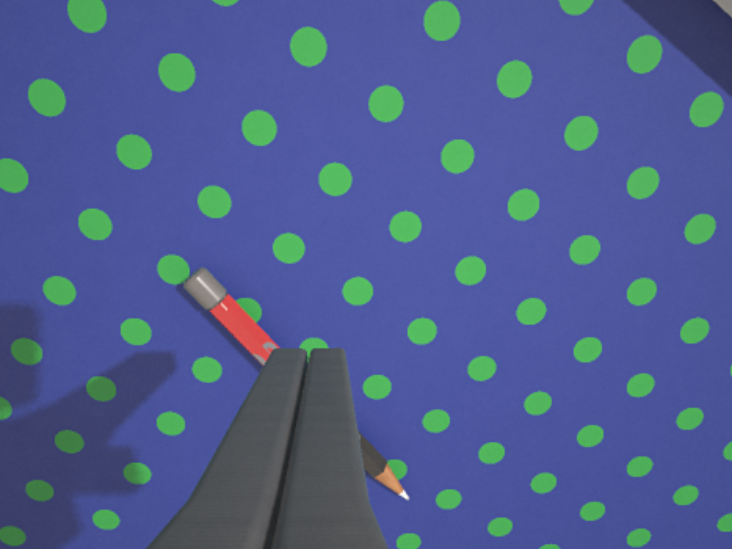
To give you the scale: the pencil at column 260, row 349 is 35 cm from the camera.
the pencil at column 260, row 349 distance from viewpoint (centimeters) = 35
